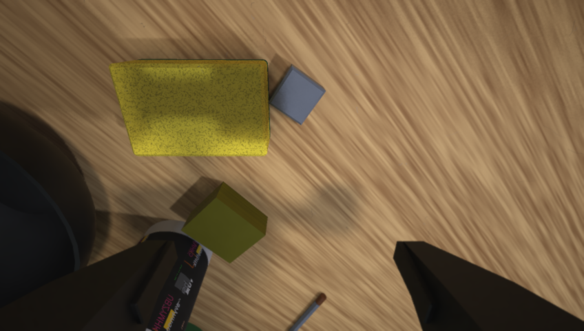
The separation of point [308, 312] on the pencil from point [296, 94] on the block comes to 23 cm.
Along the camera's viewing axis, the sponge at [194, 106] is 15 cm out.
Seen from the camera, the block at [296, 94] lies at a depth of 16 cm.
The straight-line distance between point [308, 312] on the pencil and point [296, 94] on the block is 23 cm.
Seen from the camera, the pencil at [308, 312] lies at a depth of 28 cm.
